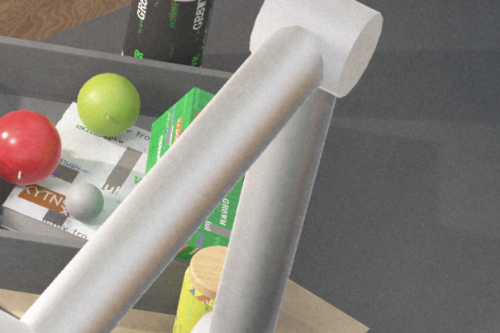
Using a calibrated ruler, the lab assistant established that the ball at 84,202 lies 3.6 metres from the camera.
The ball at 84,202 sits 3.6 metres from the camera.
